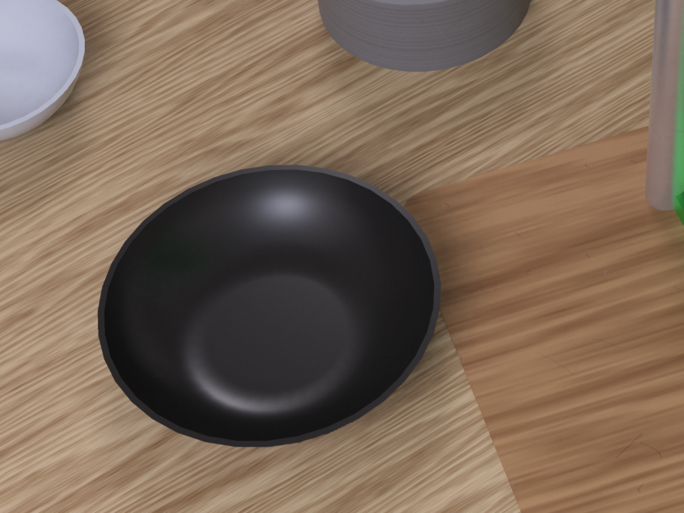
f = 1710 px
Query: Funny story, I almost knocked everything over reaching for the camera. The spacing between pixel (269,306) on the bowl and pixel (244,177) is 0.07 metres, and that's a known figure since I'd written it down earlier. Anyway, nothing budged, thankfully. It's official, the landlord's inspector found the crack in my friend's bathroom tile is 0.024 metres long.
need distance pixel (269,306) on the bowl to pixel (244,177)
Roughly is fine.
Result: The distance from pixel (269,306) on the bowl to pixel (244,177) is 0.07 metres.
